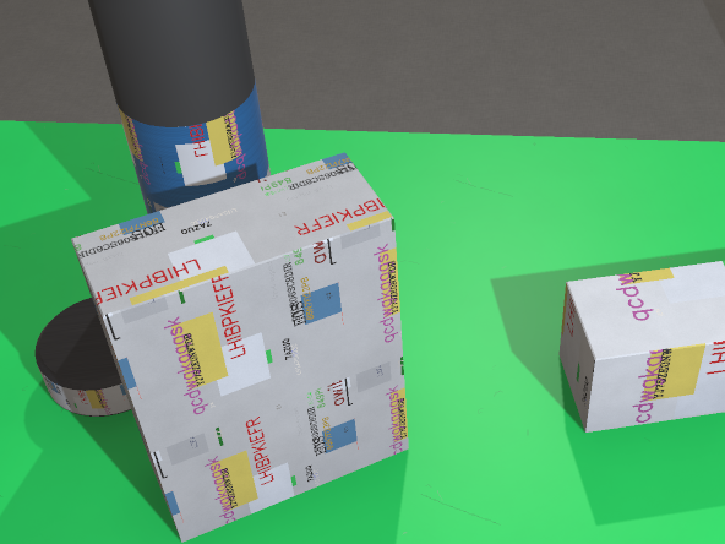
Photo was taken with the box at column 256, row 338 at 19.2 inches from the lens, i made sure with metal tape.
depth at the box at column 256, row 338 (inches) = 19.2
